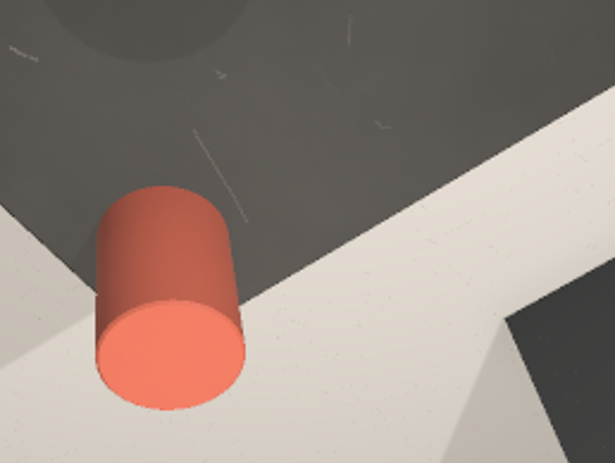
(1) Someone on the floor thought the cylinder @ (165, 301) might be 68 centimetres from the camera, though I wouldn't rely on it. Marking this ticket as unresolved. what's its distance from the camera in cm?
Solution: 38.3 centimetres
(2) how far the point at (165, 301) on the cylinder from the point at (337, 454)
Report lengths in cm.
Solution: 121.7 centimetres
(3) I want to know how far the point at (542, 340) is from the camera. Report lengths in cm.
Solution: 136.3 centimetres
